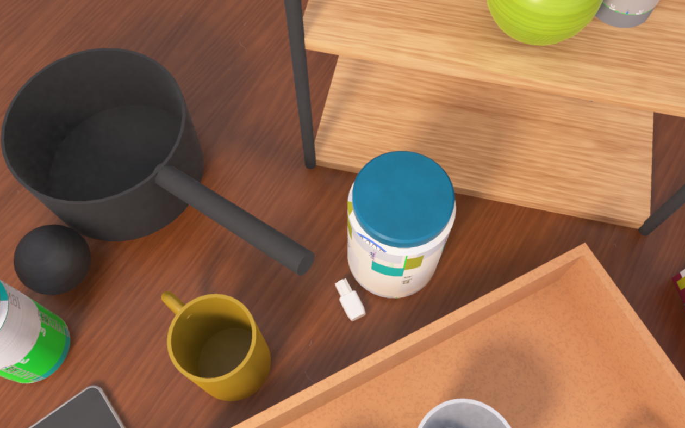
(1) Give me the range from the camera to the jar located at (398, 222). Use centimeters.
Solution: about 49.3 cm
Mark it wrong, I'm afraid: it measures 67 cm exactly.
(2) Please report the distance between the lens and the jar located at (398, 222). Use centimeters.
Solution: 67 cm
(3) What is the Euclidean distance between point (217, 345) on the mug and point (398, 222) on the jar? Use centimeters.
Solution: about 30.3 cm
